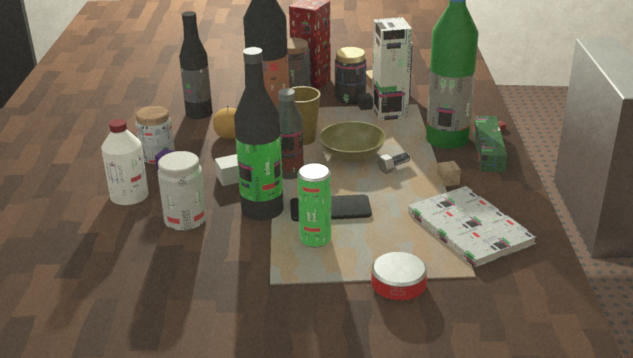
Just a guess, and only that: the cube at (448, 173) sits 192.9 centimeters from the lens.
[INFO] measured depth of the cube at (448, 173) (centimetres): 145.7
